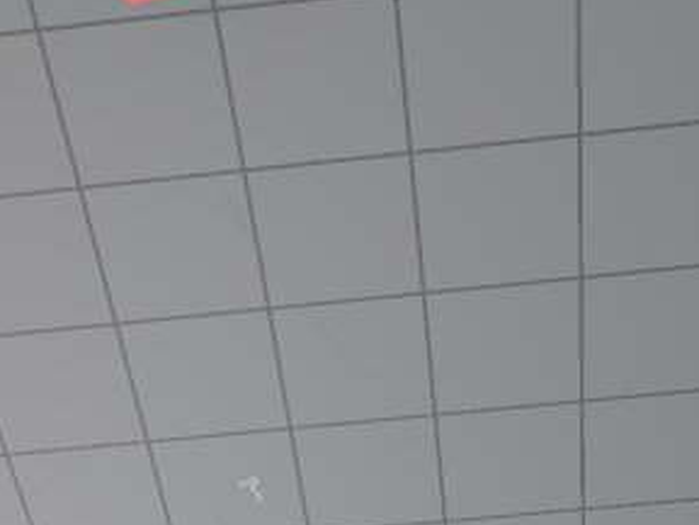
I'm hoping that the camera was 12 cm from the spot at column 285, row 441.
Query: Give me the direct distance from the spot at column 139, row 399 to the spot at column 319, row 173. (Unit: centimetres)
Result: 5.2
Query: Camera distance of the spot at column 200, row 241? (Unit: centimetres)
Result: 20.4
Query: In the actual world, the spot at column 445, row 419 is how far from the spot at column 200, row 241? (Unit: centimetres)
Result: 5.3
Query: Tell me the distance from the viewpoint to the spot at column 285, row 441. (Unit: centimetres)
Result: 22.5
